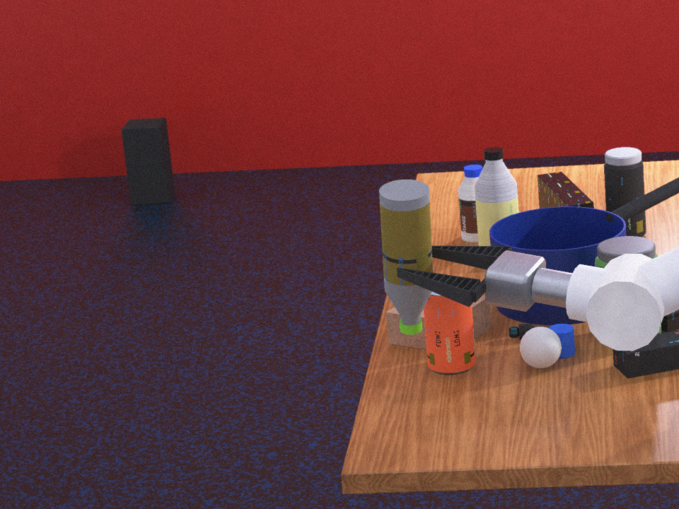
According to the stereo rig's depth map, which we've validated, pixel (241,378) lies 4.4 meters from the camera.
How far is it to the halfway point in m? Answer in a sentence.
Going by the figure you gave, it's 2.2 m.
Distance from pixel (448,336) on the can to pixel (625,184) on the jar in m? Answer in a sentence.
I get 0.57 m.
